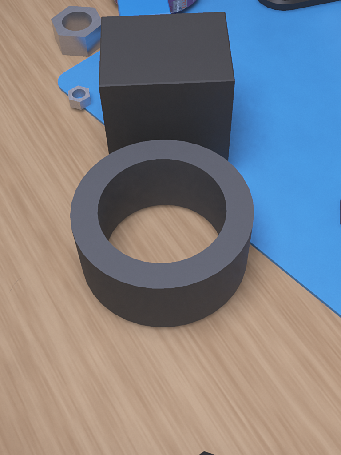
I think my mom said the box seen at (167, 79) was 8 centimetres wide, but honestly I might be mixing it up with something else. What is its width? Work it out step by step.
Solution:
Distance from the camera ≈ 37.4 cm
Edges: (98, 81), (234, 86)
Size in pixels = sqrt((234 - 98)^2 + (86 - 81)^2) = 136 px
Focal length ≈ 620 px
Actual size = distance from the camera * size in pixels / focal length = 37.4 * 136 / 620 = 8.2 cm
